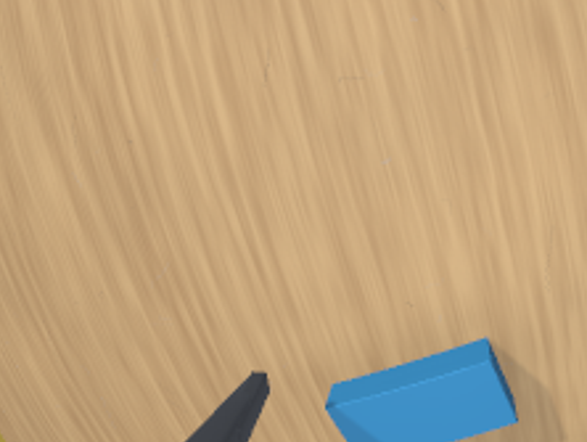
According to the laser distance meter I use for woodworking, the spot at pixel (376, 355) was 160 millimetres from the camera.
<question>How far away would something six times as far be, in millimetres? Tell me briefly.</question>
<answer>That comes to 960 millimetres.</answer>
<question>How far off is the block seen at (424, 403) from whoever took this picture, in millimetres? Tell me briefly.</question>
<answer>That's 145 millimetres.</answer>
